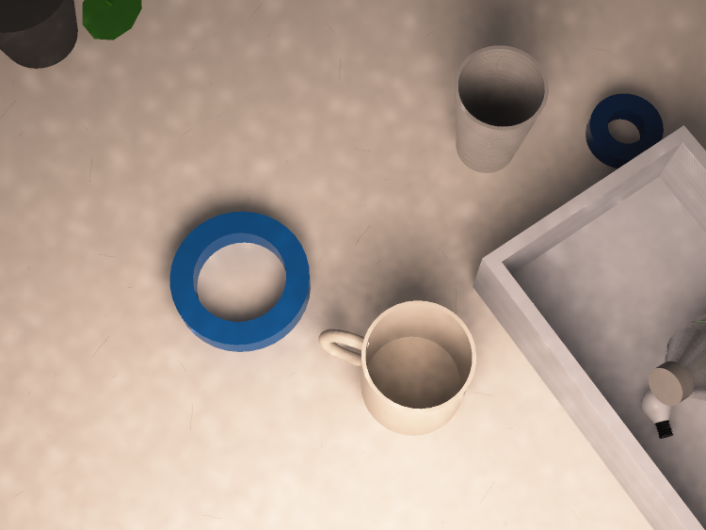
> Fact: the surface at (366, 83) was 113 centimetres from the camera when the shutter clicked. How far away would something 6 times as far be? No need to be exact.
678 centimetres
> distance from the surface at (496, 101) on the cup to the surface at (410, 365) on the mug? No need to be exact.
27 centimetres
